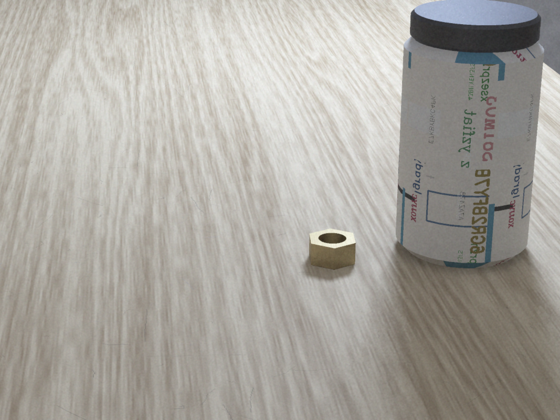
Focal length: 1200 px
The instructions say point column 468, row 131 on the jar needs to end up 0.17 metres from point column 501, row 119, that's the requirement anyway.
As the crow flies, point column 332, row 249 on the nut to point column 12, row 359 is 0.194 metres.
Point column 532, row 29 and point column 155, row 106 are 0.418 metres apart.
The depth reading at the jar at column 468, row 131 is 0.653 metres.
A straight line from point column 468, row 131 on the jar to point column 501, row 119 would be 0.019 metres long.
